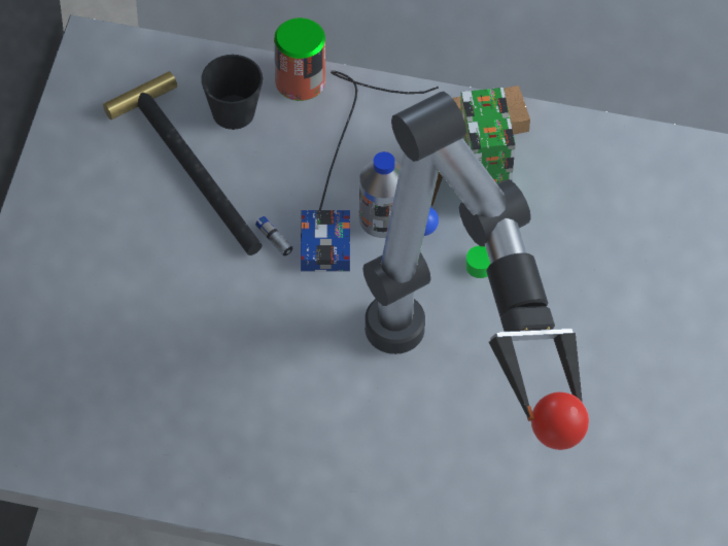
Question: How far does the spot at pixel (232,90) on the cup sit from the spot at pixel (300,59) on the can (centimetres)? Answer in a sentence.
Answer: A string stretched from the spot at pixel (300,59) on the can to the spot at pixel (232,90) on the cup would measure 13 centimetres.

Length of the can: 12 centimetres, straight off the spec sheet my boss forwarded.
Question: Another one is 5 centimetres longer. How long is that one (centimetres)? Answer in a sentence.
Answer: Going by the figure you gave, it's 17 centimetres.

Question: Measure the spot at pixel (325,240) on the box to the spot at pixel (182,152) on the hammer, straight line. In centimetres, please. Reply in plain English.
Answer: Straight-line distance, the spot at pixel (325,240) on the box to the spot at pixel (182,152) on the hammer: 25 centimetres.

